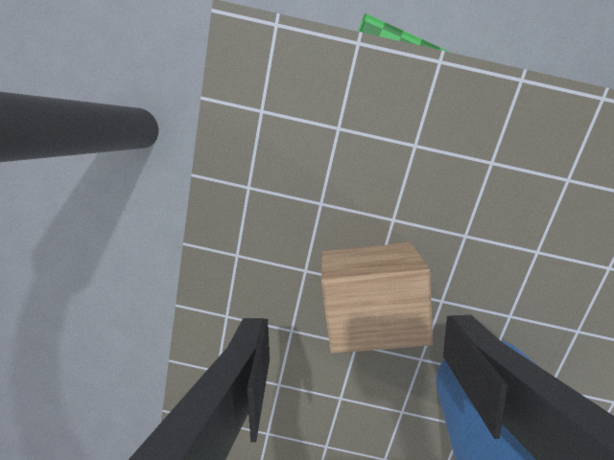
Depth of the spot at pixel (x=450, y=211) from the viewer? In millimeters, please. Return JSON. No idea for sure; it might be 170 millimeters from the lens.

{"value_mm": 189}

